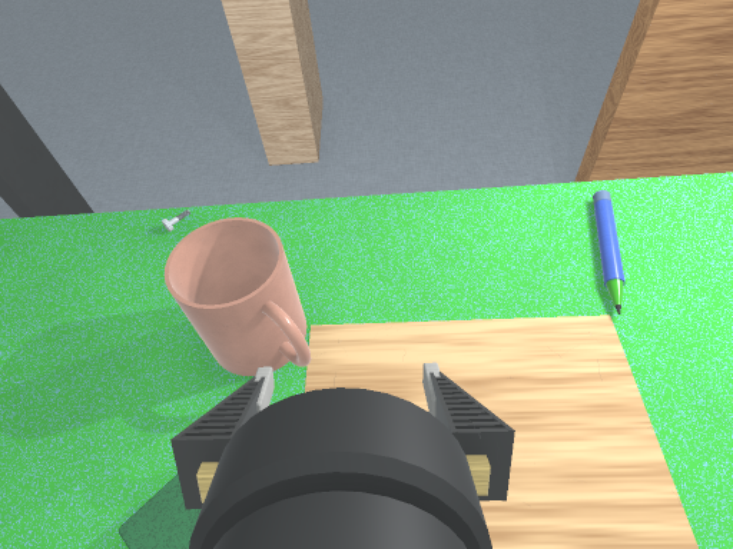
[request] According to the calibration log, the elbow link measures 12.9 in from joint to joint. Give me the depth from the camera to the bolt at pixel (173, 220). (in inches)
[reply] roughly 19.8 in
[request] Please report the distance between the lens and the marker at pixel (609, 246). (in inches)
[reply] roughly 16.9 in
